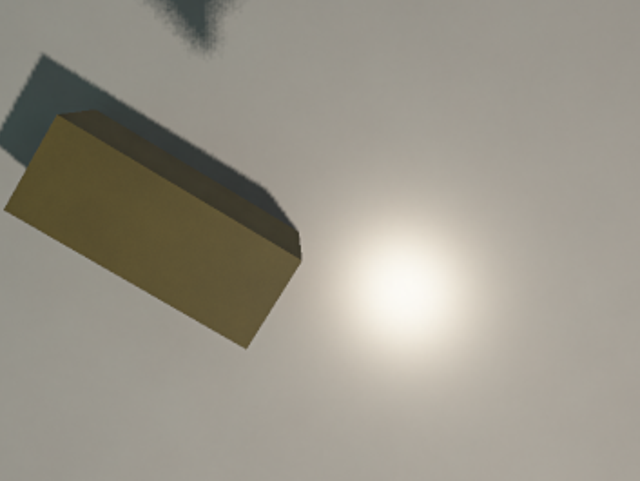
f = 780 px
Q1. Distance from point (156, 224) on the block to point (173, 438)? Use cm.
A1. approx. 13.7 cm

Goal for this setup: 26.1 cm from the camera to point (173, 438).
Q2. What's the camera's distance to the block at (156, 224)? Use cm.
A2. approx. 31.2 cm

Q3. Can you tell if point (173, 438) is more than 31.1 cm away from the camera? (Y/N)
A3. Y

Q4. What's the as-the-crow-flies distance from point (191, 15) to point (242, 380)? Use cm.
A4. approx. 17.8 cm

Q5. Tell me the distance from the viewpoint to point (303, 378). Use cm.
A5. approx. 39.5 cm

